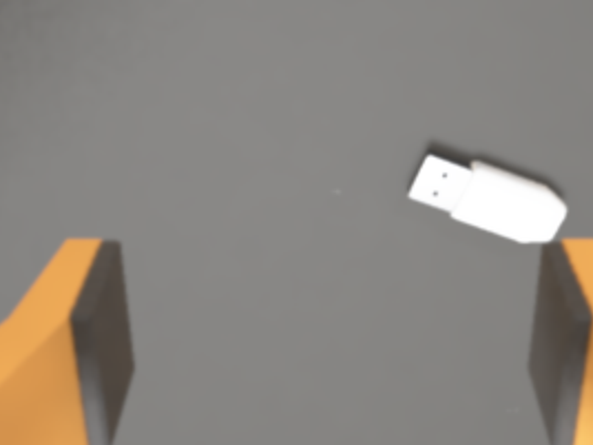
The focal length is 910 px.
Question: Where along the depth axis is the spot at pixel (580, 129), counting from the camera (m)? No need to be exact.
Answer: approximately 0.22 m

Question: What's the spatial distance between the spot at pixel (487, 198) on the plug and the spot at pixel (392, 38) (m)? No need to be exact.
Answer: approximately 0.05 m

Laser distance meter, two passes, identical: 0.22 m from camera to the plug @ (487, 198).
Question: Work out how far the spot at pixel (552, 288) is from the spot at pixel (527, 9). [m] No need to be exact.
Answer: approximately 0.12 m

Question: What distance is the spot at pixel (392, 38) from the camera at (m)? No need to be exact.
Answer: approximately 0.21 m

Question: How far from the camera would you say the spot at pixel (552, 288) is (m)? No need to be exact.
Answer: approximately 0.1 m

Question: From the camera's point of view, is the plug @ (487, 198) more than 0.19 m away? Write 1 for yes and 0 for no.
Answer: 1

